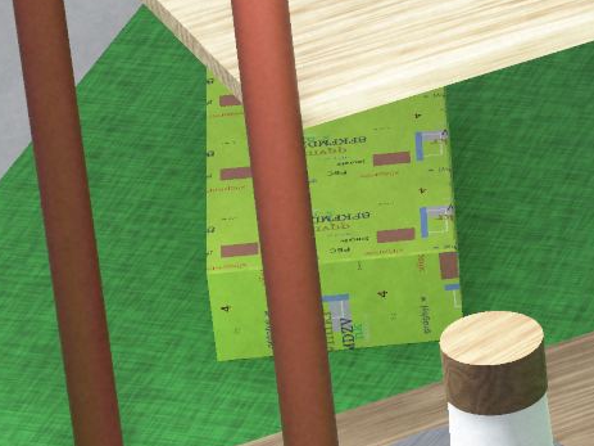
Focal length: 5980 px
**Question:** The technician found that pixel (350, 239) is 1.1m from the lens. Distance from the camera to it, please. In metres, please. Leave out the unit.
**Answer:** 1.1

